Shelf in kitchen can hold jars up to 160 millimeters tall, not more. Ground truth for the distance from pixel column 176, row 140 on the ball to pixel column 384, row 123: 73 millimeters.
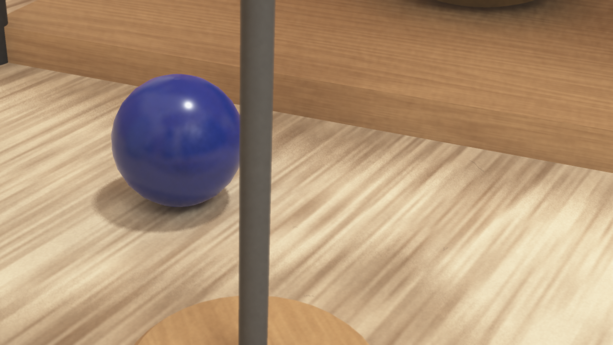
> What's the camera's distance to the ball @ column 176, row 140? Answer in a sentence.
It's 191 millimeters away.
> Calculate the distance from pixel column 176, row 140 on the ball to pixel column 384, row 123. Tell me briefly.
Straight line: 73 millimeters.
